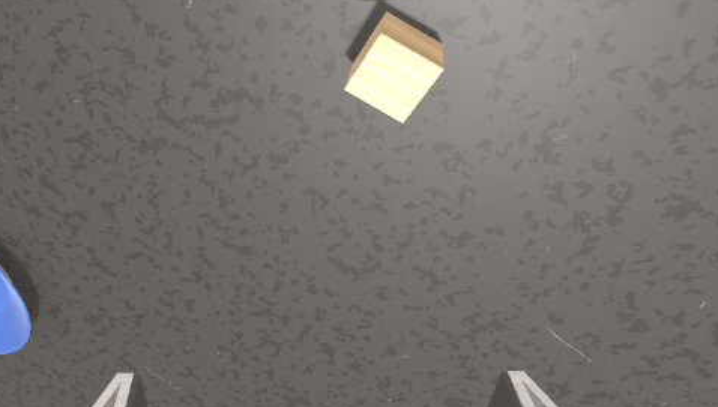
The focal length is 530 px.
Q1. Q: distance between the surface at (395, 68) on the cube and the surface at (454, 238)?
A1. 141 mm

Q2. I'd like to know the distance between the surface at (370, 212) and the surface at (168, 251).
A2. 165 mm

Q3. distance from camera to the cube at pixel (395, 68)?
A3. 256 mm

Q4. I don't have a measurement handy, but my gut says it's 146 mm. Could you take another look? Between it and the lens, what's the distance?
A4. 256 mm

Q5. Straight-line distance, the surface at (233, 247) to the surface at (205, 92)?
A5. 126 mm

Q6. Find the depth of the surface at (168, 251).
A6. 401 mm

